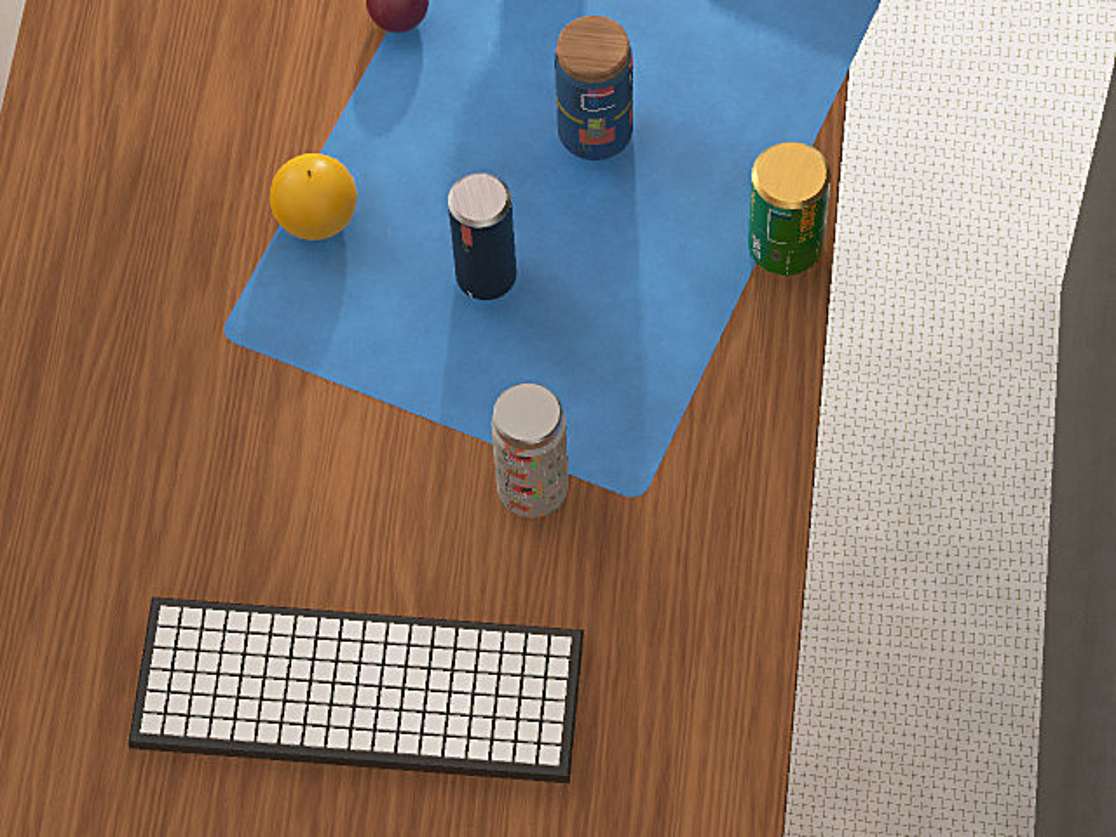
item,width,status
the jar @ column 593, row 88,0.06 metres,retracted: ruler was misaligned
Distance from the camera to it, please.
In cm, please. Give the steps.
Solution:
Physical size ≈ 6.4 cm
Opposite edges: (557, 88), (632, 88)
Apparent size = 632 - 557 = 75 px
Focal length ≈ 3210 px
Depth = focal length · physical size / apparent size = 3210 · 6.4 / 75 = 273.9 cm
